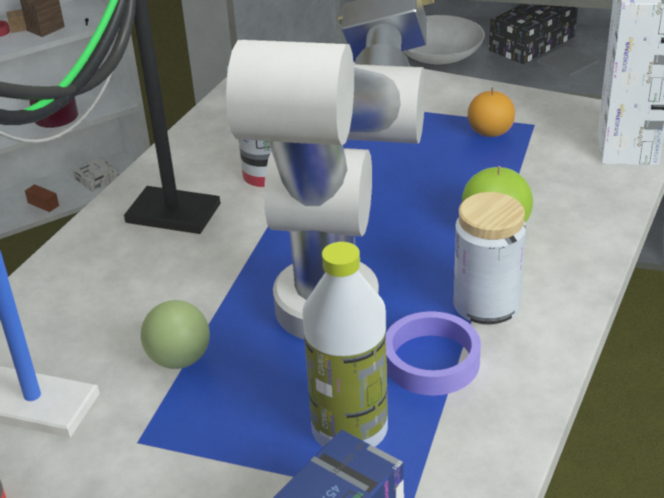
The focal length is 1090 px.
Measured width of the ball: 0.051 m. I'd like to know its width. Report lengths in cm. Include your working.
True size: about 5.1 cm (from the question)
No estimate is needed, so the answer is 5.1 cm.
